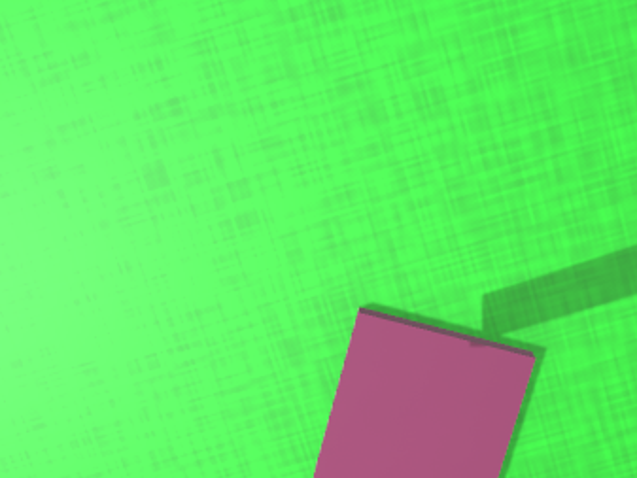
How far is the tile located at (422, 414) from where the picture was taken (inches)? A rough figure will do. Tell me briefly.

About 9in.

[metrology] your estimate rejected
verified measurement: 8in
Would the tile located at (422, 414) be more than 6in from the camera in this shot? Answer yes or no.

yes

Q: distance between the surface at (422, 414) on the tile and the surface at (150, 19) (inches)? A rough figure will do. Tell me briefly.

Straight line: 5in.

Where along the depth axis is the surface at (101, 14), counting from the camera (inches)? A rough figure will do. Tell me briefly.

8in.

